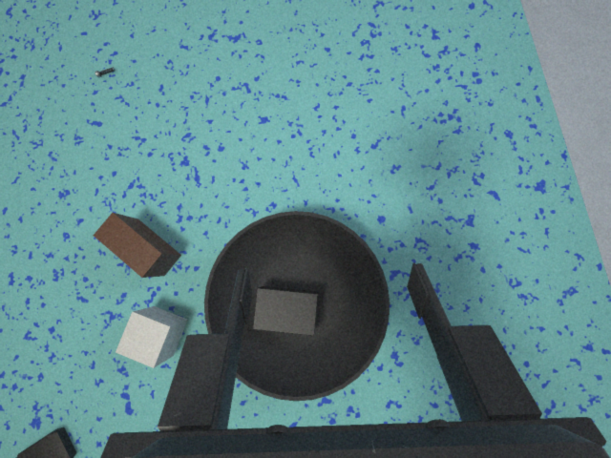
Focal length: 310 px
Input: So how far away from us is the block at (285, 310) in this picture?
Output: The block at (285, 310) sits about 24.8 centimeters away.
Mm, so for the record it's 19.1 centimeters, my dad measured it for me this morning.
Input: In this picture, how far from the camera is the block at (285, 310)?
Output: 19.1 centimeters, as you mentioned.
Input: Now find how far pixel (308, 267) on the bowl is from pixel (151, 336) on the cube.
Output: It comes to 10.7 centimeters.
